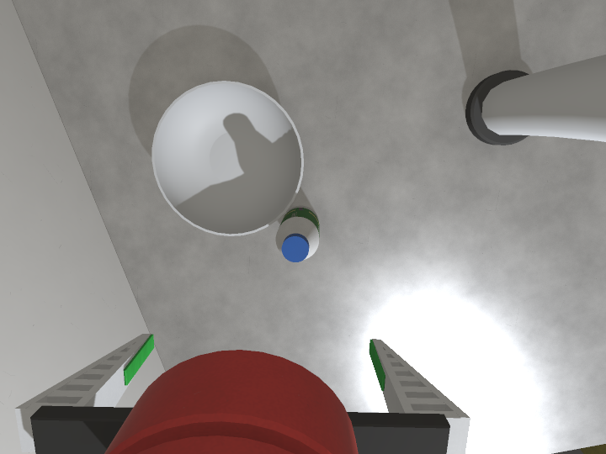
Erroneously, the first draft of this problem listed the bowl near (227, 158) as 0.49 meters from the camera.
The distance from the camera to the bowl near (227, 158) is 0.51 meters.
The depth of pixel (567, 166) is 0.5 meters.
